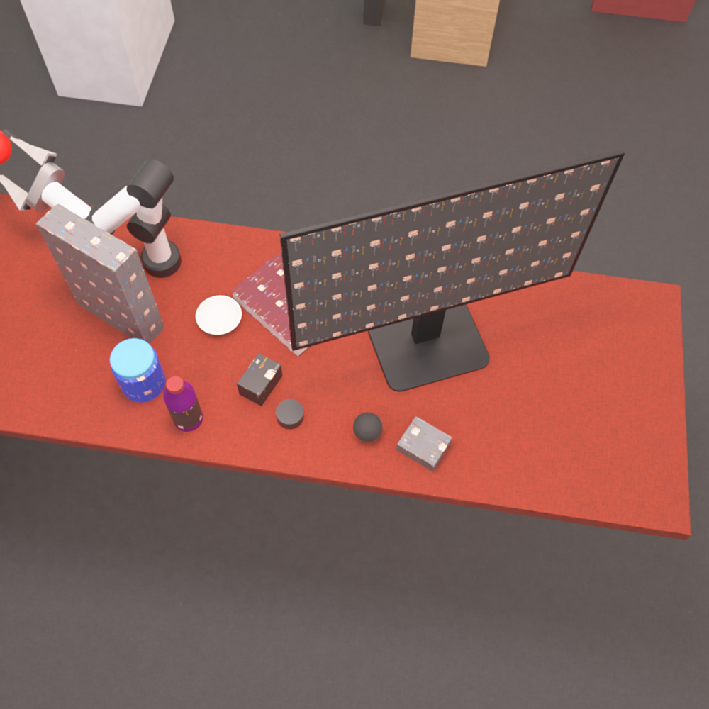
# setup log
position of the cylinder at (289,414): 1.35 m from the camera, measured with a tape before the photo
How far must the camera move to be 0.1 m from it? 1.25 m.
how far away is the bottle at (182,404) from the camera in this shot 1.27 m.
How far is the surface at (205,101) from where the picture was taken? 2.59 m.
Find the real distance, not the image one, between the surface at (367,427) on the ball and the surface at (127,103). 1.71 m.
